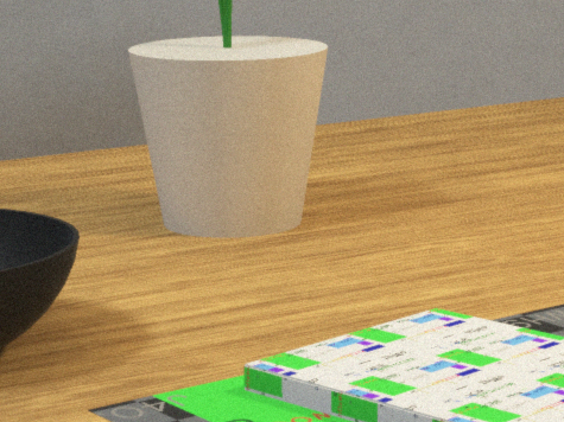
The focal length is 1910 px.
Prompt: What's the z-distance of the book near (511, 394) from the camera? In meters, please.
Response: Approximately 0.95 m.

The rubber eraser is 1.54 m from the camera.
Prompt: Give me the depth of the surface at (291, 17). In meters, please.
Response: About 3.86 m from the camera.

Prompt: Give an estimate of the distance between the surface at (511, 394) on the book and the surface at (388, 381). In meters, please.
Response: Around 0.07 m.

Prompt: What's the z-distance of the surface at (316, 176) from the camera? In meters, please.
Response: Maybe 1.59 m.

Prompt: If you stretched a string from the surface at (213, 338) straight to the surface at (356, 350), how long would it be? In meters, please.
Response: Approximately 0.11 m.

